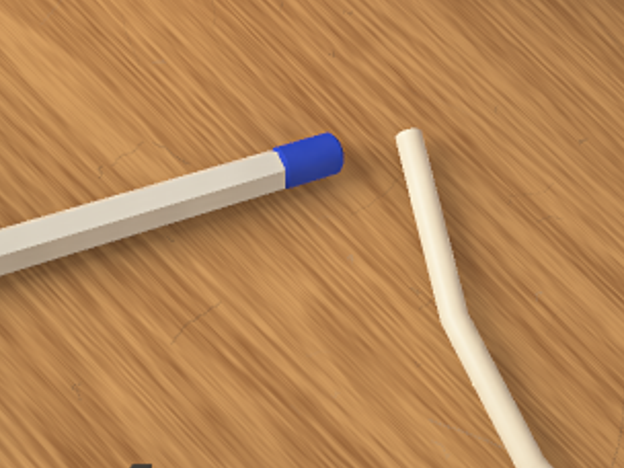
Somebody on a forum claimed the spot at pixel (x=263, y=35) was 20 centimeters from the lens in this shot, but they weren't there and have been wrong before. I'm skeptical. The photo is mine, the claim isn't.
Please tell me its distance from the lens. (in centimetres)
22.4 centimeters
